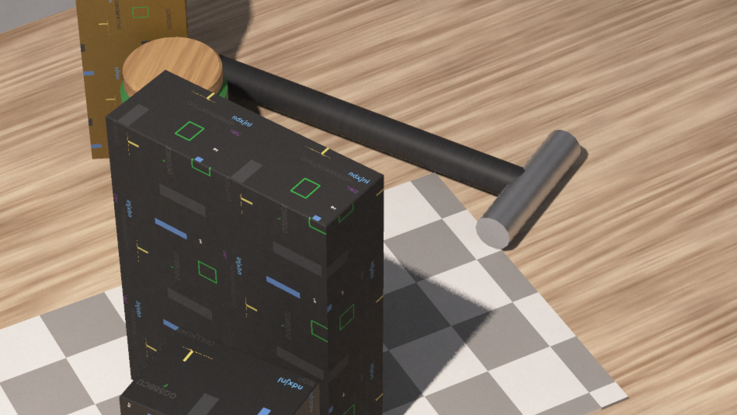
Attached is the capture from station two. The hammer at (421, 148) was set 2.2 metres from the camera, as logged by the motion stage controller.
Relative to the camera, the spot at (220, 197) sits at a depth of 1.78 metres.
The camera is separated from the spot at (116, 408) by 1.99 metres.
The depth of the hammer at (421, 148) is 2.2 metres.
